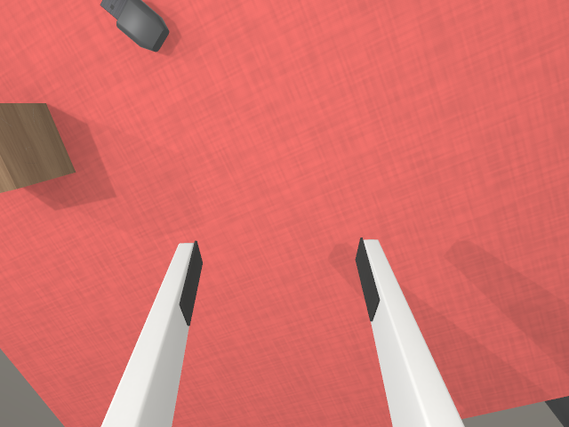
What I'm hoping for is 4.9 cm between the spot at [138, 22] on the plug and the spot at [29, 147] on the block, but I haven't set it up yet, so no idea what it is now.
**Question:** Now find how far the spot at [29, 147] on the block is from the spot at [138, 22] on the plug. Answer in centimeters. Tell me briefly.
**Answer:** Somewhere around 8.8 cm.

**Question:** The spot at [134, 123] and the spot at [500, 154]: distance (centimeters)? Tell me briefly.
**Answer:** roughly 20.4 cm

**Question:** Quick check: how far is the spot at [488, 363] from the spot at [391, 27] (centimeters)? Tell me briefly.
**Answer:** Roughly 21.7 cm.

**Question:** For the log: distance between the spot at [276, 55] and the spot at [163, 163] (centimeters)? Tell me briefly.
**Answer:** I'd say 9 cm.

